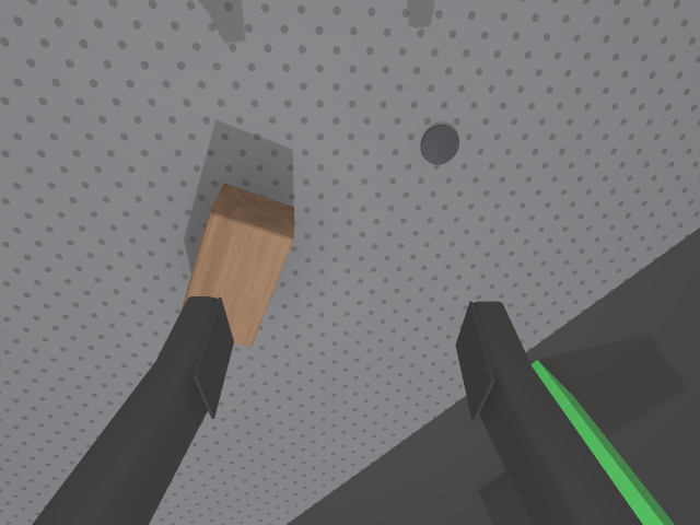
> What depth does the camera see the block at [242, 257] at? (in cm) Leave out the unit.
18.9
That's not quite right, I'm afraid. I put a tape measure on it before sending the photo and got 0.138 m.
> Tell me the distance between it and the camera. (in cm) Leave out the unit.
13.8
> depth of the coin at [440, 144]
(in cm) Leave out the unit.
15.8
